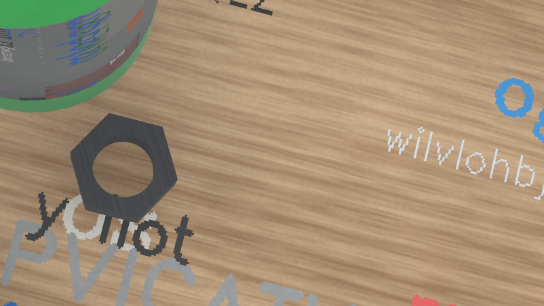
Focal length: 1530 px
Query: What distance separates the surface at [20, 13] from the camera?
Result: Roughly 227 millimetres.
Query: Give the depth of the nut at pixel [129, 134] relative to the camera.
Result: 307 millimetres from the camera.
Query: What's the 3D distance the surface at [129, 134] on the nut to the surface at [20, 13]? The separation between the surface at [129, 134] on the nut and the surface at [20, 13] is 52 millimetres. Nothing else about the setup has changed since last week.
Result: 52 millimetres
